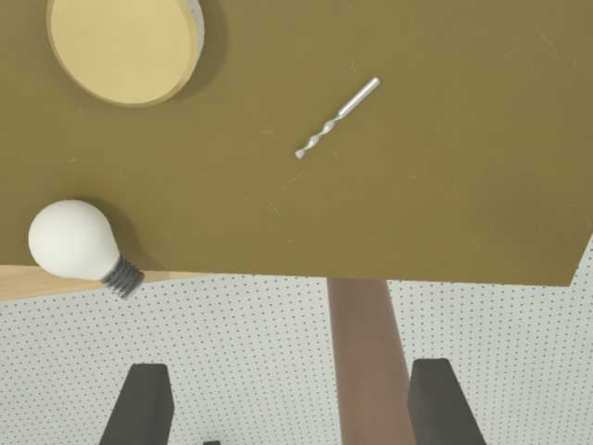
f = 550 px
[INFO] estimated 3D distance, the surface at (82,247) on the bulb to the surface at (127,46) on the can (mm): 140
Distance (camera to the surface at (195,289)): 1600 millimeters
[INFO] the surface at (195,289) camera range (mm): 1600
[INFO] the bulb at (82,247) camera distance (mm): 381
